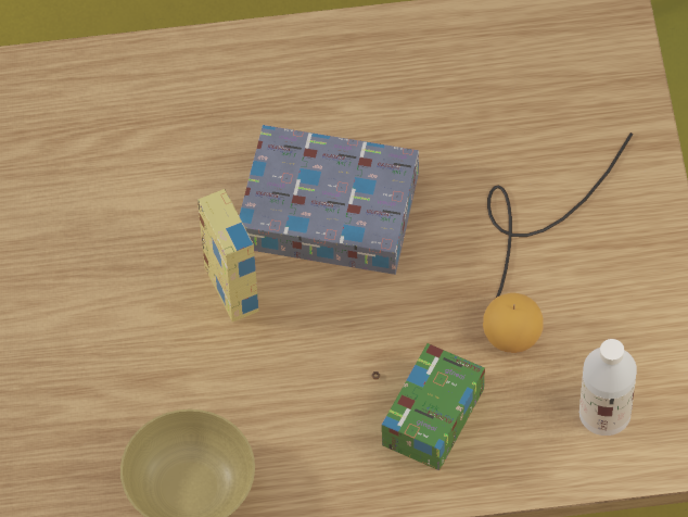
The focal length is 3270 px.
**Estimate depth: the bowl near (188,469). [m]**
4.23 meters from the camera.

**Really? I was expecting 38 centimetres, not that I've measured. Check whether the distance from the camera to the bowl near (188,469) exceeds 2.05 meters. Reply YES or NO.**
YES.

